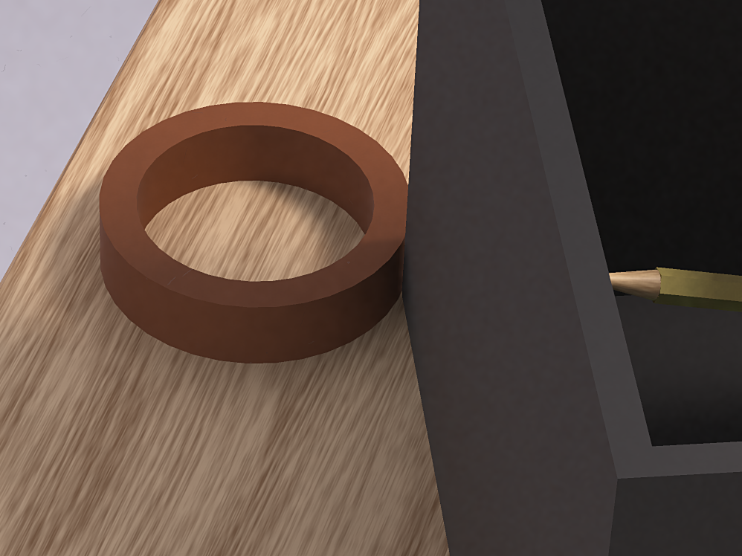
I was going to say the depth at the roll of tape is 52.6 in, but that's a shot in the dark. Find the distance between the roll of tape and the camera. 43.9 in.
